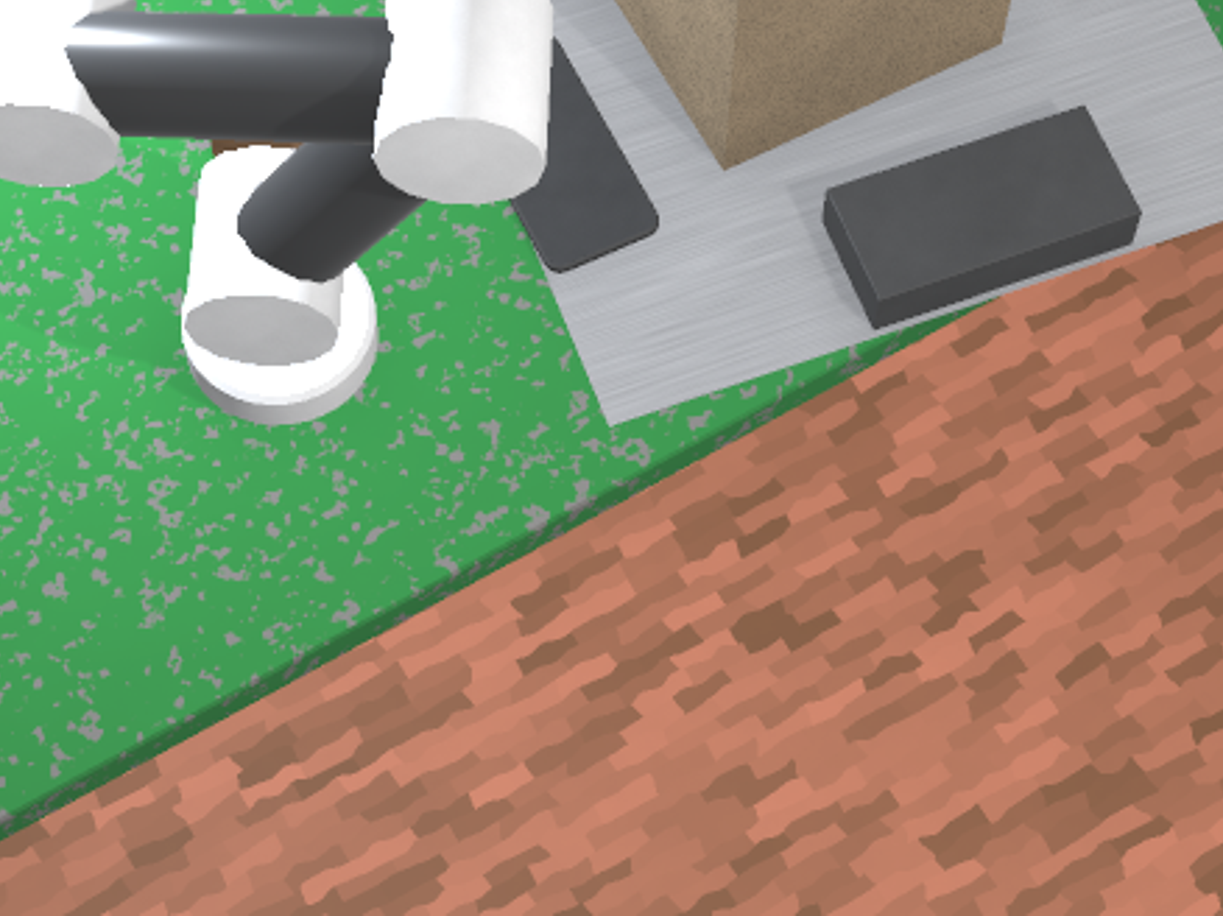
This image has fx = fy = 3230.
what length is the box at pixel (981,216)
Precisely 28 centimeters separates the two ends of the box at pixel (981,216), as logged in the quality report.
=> 28 centimeters
